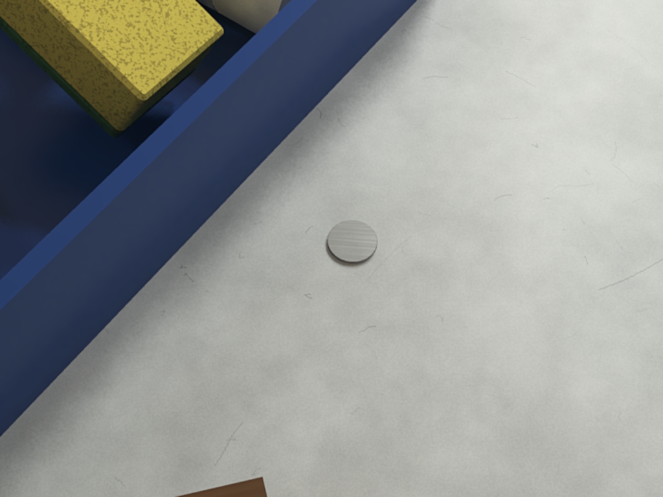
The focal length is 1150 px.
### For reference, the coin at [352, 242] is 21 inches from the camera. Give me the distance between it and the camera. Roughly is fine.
21 inches.

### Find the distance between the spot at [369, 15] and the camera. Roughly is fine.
23 inches.

